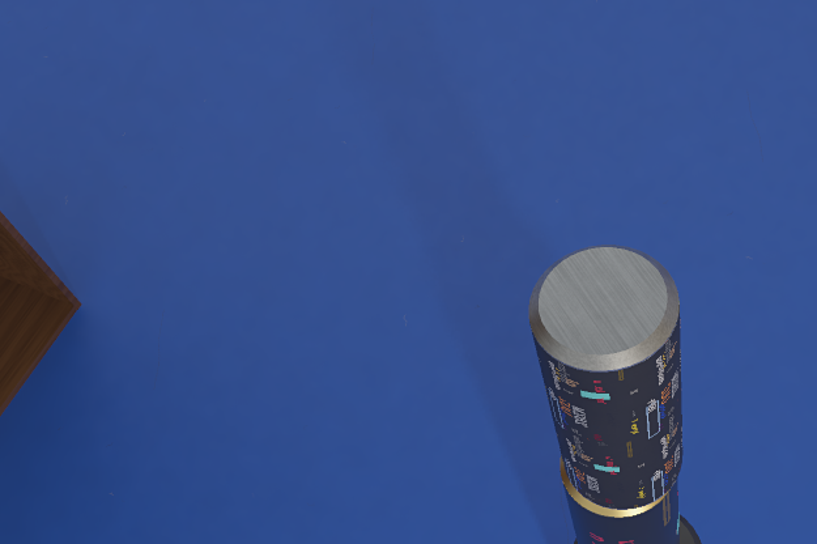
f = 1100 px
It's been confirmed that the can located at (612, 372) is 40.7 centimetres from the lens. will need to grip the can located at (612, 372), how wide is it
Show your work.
Distance ≈ 40.7 cm, as given
Opposite edges: (544, 379), (680, 374)
Apparent size = √((680 - 544)² + (379 - 374)²) = 136 px
Actual size = distance × apparent size / focal length = 40.7 × 136 / 1100 = 5.0 cm
